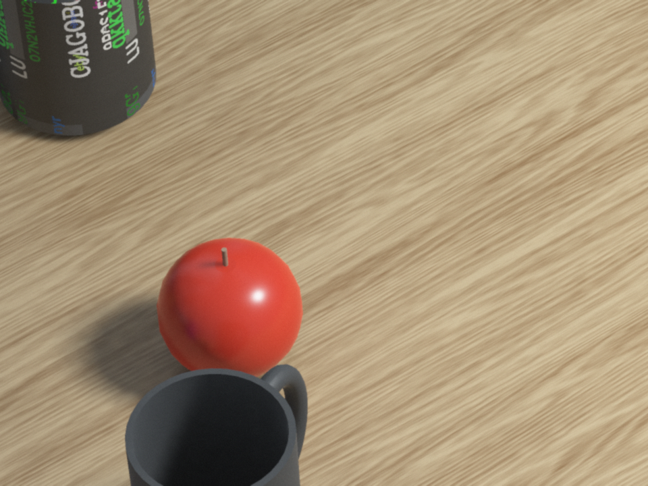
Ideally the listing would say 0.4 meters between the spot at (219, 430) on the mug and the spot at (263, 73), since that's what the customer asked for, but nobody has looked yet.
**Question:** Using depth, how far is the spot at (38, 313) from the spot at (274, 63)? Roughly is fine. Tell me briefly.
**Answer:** About 0.2 meters.

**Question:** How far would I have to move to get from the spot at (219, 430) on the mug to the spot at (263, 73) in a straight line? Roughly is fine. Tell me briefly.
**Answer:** ~0.3 meters

